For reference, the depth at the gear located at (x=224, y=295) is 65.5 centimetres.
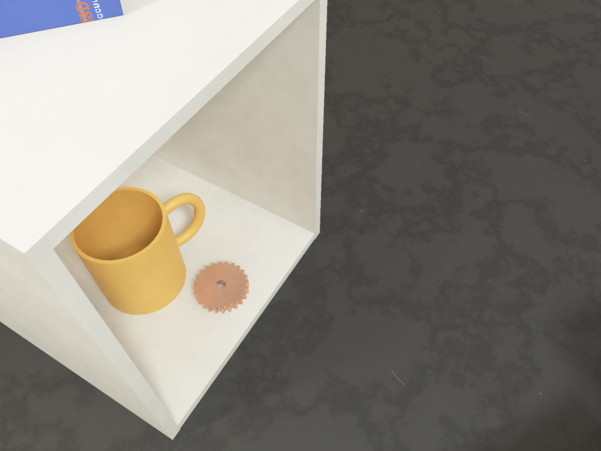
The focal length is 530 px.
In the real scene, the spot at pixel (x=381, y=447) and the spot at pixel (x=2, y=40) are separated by 51.7 centimetres, point to point.
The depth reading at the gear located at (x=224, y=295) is 65.5 centimetres.
